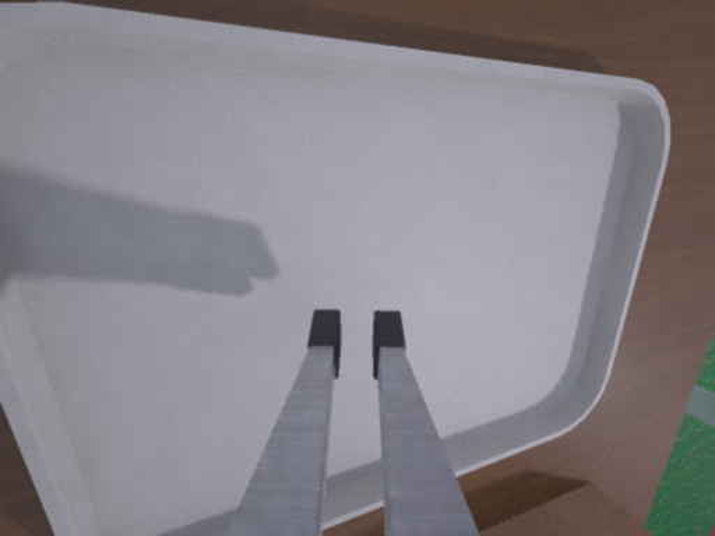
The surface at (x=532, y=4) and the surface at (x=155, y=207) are 0.157 m apart.
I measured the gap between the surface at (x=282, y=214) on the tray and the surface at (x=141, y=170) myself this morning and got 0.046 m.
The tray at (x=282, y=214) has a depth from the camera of 0.122 m.
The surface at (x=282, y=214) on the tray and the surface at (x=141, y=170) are 0.046 m apart.
